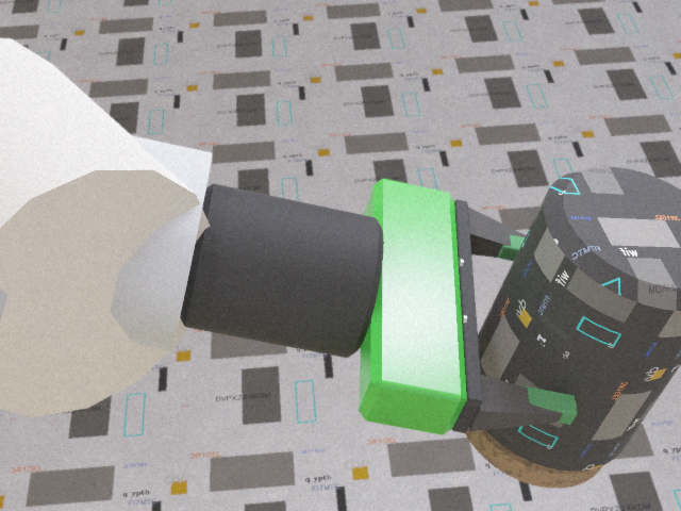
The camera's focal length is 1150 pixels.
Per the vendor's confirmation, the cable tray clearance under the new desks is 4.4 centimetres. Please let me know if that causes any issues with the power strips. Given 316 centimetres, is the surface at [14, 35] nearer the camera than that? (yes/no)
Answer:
Yes.
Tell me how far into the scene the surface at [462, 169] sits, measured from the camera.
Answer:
218.9 centimetres.
